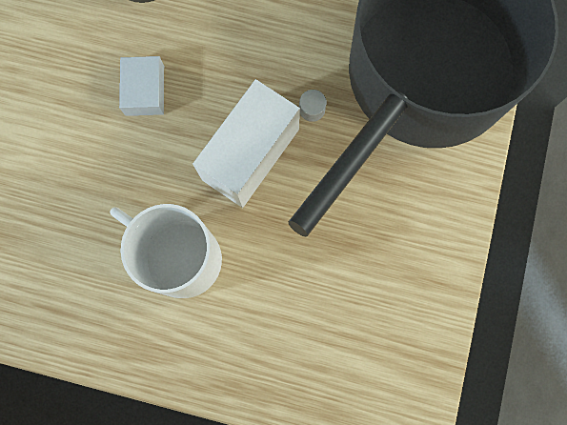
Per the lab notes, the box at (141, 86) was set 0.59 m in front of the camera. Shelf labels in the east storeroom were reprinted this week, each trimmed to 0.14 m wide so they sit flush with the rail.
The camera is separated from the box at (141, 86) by 0.59 m.
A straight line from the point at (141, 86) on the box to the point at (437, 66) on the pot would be 0.288 m long.
